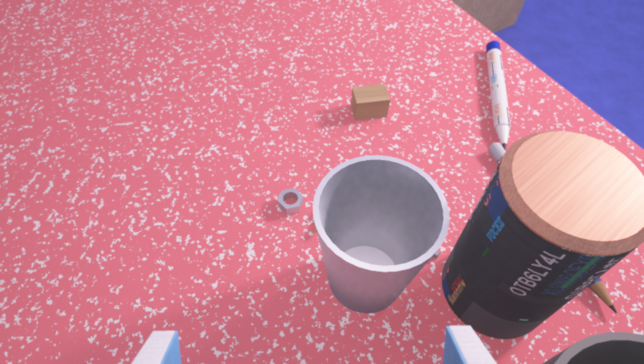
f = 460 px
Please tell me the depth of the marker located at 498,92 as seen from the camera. approx. 15.3 inches
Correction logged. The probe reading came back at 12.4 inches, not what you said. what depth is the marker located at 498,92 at 12.4 inches
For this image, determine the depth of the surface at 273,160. approx. 11.4 inches
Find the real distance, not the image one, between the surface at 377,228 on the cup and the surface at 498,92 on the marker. approx. 5.8 inches
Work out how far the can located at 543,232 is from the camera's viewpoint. approx. 6 inches
